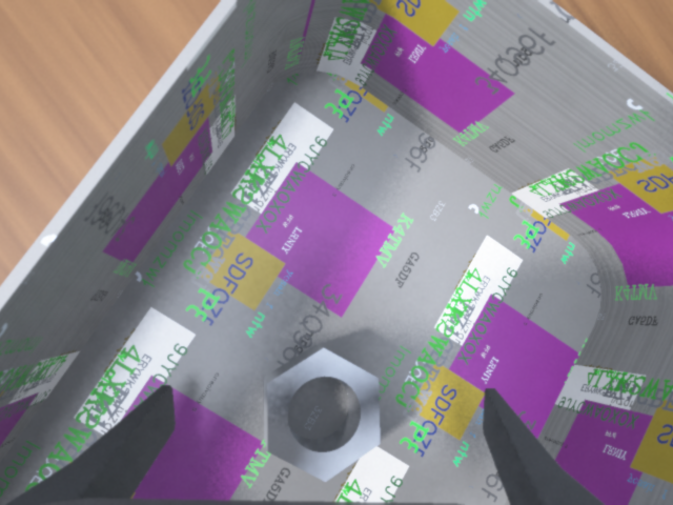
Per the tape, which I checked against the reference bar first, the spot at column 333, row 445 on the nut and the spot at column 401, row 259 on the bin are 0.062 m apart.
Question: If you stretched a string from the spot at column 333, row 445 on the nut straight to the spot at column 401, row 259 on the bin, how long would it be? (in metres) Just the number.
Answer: 0.062

